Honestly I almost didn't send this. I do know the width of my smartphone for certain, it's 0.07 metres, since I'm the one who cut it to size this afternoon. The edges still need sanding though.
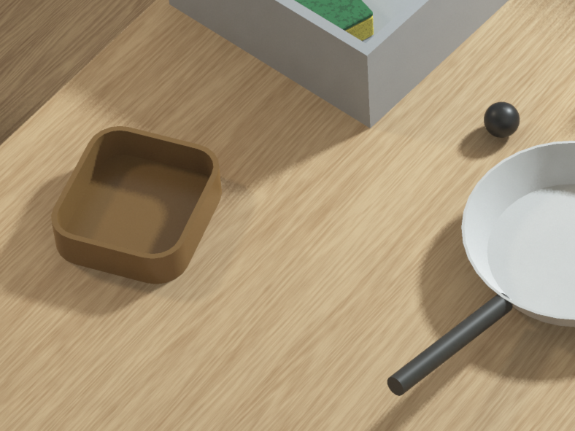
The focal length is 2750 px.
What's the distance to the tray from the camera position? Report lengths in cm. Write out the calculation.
True span ≈ 15.7 cm
Edges: (65, 185), (208, 223)
Apparent span = √((208 − 65)² + (223 − 185)²) = 148 px
Distance = focal length × true span / apparent span = 2750 × 15.7 / 148 = 291.7 cm
